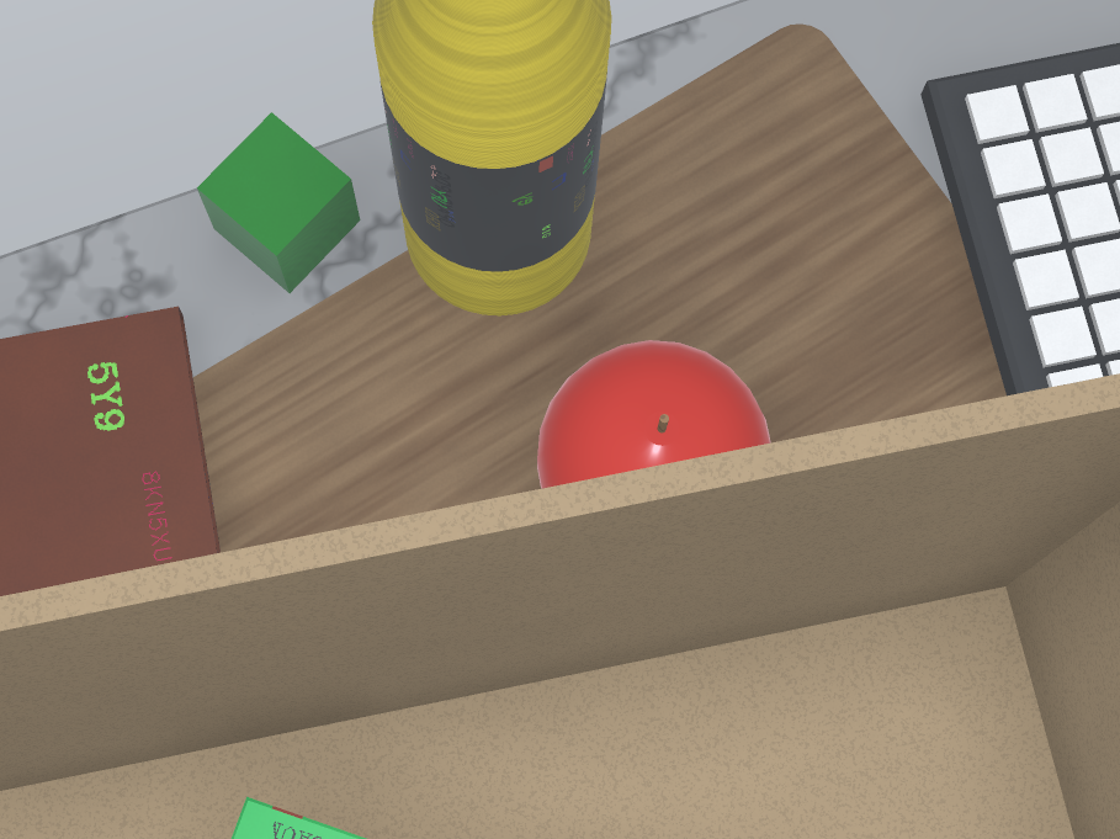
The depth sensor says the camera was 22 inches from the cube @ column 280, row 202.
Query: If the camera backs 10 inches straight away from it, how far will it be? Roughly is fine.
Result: Going by the figure you gave, it's 32 inches.
